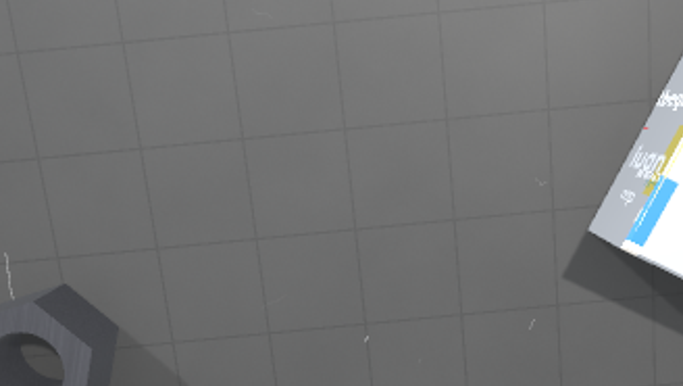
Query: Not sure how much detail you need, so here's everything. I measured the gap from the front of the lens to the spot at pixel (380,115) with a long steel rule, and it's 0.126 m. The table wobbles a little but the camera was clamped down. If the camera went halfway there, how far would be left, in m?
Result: 0.063
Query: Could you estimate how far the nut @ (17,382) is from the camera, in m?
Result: 0.131
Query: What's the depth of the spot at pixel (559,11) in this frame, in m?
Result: 0.121
